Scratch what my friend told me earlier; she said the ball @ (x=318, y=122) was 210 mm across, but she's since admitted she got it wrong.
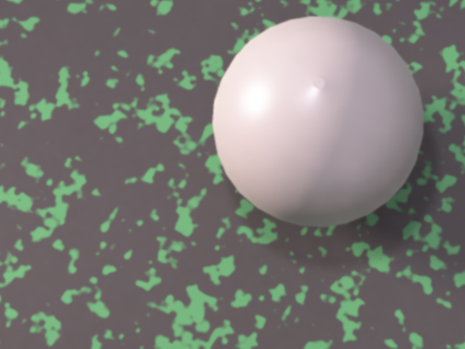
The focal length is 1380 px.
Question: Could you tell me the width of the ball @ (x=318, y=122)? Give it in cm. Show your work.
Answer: Depth ≈ 46.0 cm
Endpoints: (224, 168), (410, 75)
Apparent size = √((410 − 224)² + (168 − 75)²) = 208 px
Physical size = depth × apparent size / focal length = 46.0 × 208 / 1380 = 6.9 cm
